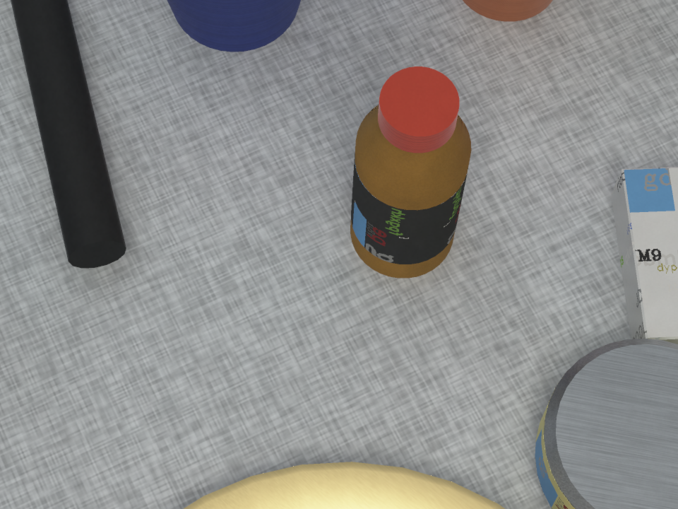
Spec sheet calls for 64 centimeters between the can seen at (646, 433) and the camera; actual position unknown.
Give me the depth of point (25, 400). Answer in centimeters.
The depth is 65.5 centimetres.
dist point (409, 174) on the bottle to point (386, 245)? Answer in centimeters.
approx 5.9 centimetres
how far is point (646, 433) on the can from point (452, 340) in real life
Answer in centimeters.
Around 9.5 centimetres, point to point.
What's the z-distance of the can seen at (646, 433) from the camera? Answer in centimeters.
The depth is 61.7 centimetres.
